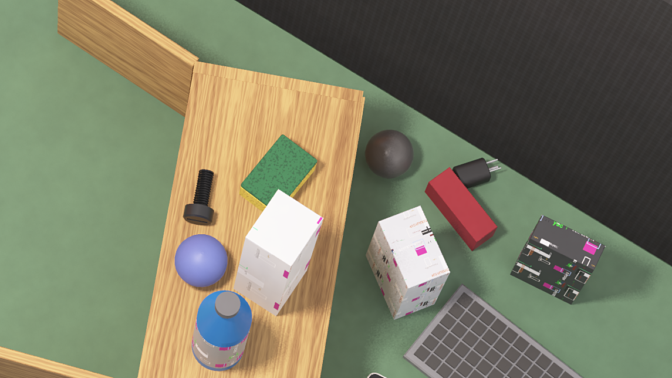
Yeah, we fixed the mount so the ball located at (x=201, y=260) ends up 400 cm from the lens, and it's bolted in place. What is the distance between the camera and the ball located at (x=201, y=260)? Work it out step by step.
Distance from the camera ~ 400.0 cm (given)
No estimate is needed, so the answer is 400.0 cm.
